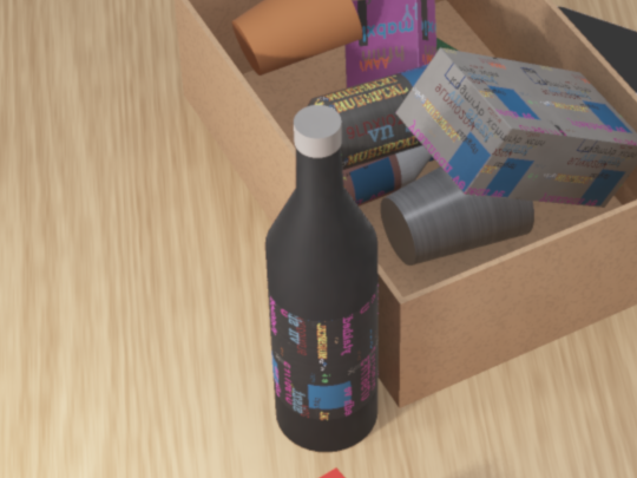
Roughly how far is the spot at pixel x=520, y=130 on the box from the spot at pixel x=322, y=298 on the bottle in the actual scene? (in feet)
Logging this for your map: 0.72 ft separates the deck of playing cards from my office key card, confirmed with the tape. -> 0.7
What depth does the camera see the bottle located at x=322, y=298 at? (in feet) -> 4.3
